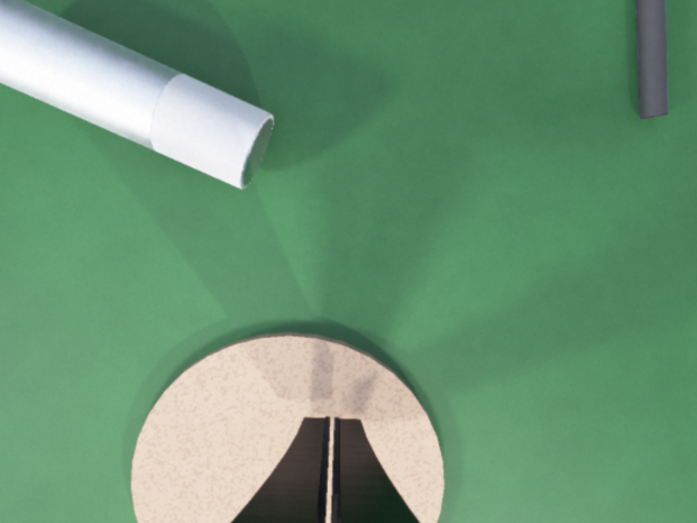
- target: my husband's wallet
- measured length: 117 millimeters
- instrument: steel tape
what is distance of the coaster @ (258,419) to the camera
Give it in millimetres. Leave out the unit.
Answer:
129
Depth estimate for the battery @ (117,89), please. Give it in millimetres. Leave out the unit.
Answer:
100
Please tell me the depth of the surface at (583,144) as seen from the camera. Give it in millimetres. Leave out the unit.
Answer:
127
